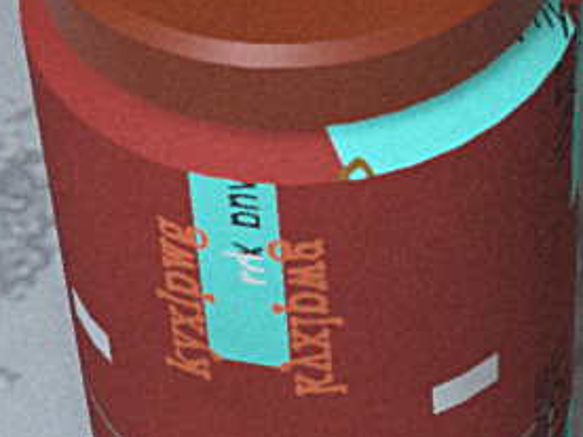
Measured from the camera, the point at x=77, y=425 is 48 cm away.
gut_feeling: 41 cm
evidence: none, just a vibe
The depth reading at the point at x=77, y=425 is 48 cm.
